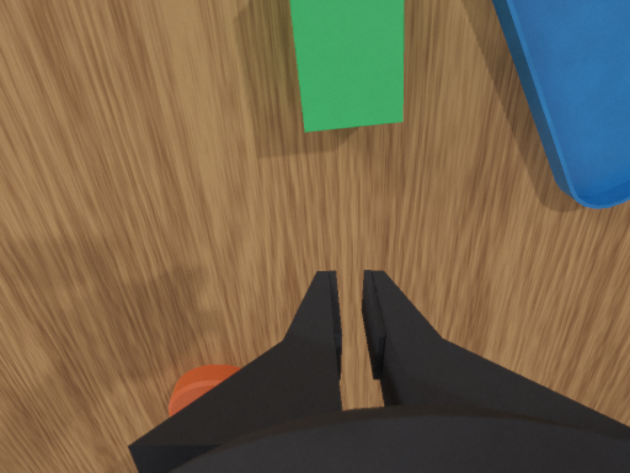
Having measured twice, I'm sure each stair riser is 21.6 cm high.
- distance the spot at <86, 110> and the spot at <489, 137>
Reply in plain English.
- Just about 24.6 cm.
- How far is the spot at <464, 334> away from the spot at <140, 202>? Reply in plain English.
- ~27.3 cm
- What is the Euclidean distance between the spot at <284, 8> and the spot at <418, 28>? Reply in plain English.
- My estimate is 7.4 cm.
